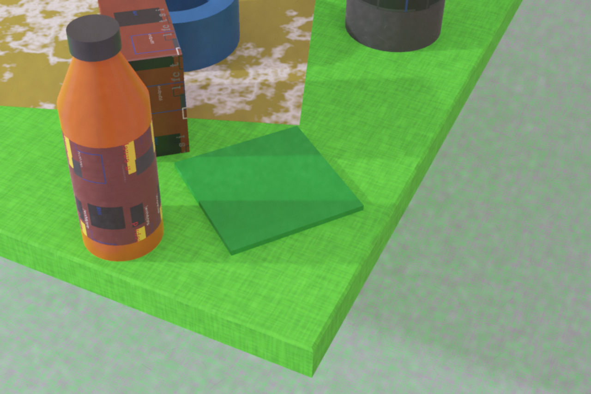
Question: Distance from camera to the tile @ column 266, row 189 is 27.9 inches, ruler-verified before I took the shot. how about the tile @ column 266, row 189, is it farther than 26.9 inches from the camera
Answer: Yes

